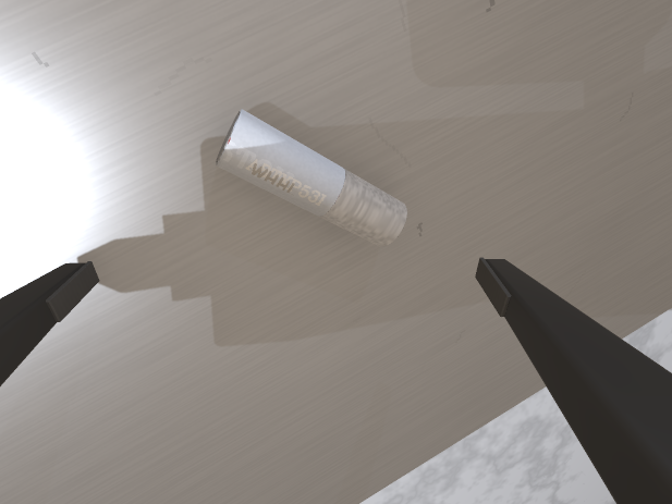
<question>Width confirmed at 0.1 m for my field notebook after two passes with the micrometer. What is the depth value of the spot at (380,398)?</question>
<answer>0.138 m</answer>
